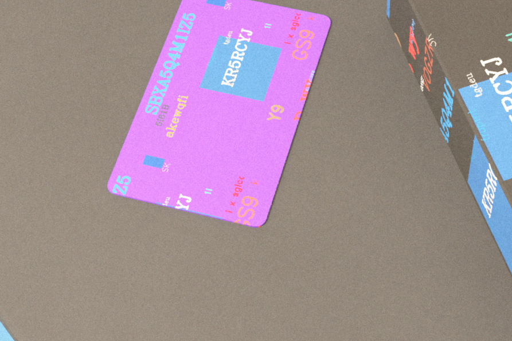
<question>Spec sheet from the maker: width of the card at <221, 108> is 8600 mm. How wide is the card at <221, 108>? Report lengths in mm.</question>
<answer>That 8600 mm doesn't fit this picture. I'd estimate 54 mm.</answer>
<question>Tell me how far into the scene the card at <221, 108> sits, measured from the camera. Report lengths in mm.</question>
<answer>430 mm</answer>
